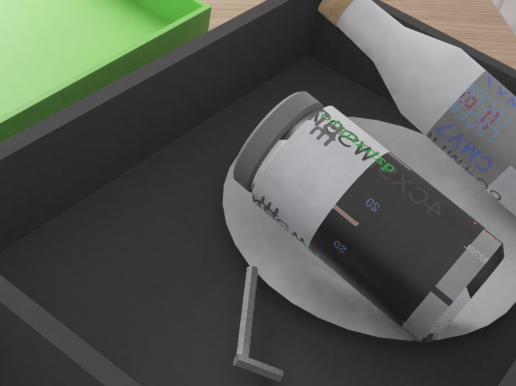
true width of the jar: 7 centimetres.
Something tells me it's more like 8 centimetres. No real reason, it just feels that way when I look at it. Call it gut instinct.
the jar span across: 7 centimetres.
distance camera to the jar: 46 centimetres.
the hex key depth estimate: 48 centimetres.
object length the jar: 15 centimetres.
